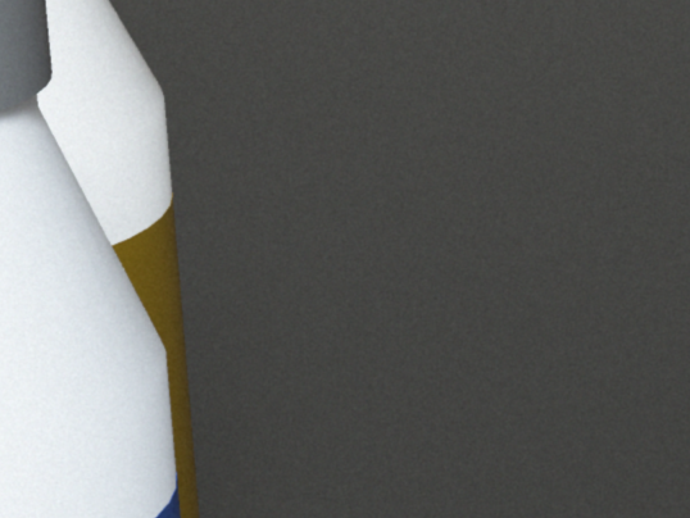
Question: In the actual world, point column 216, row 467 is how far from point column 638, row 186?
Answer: Approx. 6.3 inches.

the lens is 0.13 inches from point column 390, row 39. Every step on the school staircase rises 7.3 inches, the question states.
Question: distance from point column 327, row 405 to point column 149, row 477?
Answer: Approx. 11.4 inches.

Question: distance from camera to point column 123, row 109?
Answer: Approx. 25.2 inches.

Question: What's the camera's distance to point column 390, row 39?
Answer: Roughly 40.4 inches. The 0.13 inches figure must have the wrong number or unit.

